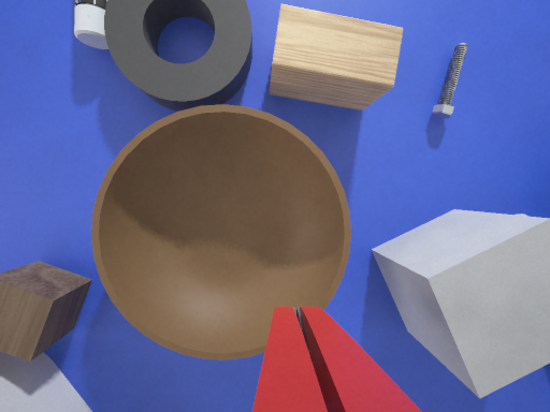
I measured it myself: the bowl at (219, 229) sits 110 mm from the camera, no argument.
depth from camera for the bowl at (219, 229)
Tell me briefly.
According to the information above, 110 mm.
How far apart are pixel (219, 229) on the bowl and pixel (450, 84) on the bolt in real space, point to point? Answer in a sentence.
I get 107 mm.
